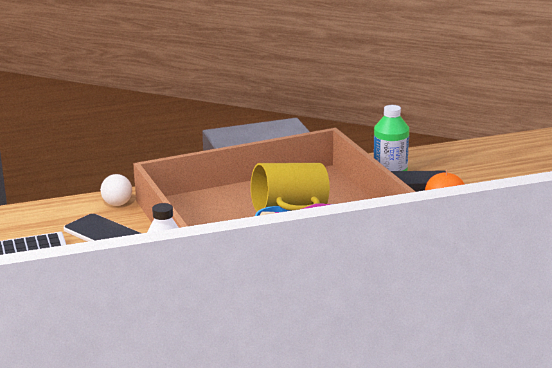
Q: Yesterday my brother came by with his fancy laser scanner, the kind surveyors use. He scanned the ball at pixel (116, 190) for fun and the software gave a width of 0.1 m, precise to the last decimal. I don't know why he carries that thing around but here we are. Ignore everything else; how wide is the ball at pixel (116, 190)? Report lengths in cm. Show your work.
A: Real span ≈ 10.0 cm (from the question)
So the width is 10.0 cm.
